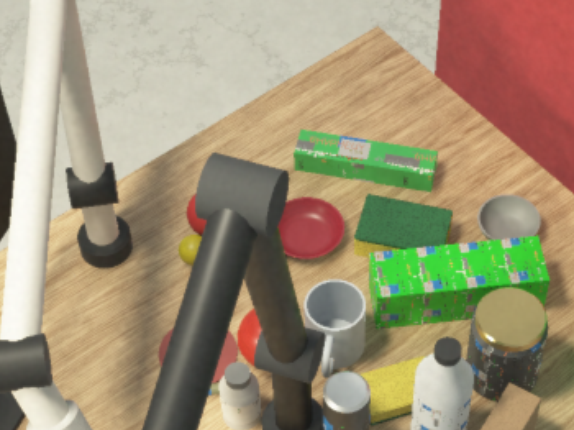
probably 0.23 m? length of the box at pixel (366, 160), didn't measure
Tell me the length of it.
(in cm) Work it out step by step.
Distance from the camera: about 186.7 cm
Edges: (296, 149), (435, 171)
Apparent span = sqrt((435 - 296)^2 + (171 - 149)^2) = 141 px
Focal length: about 1400 px
Real span = distance from the camera * apparent span / focal length = 186.7 * 141 / 1400 = 18.8 cm
